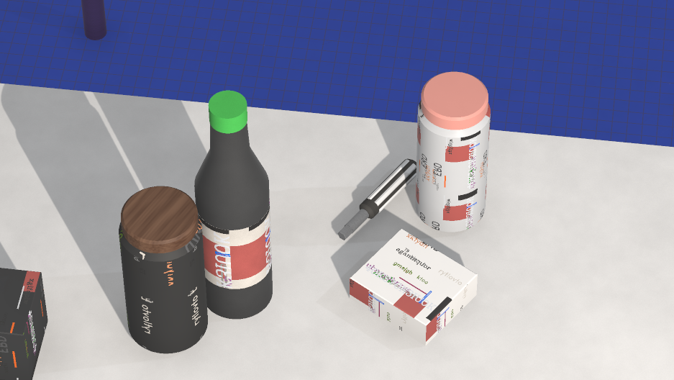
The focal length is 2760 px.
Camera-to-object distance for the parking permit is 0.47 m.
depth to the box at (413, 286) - 2.29 m
